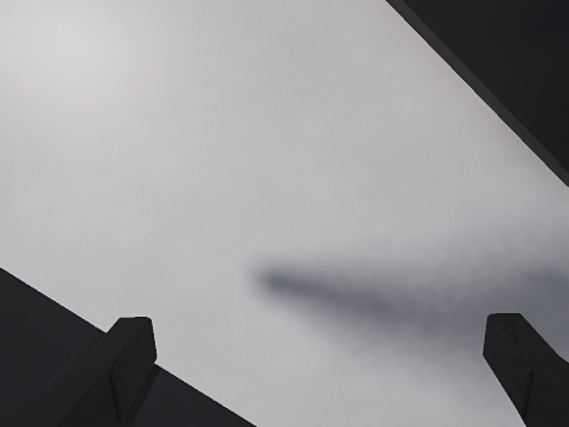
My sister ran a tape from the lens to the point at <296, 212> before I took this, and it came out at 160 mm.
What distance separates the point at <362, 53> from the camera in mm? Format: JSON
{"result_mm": 140}
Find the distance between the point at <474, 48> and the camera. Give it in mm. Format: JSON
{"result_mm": 129}
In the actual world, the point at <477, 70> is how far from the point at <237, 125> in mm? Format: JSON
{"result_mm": 85}
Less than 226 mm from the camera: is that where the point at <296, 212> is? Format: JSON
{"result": true}
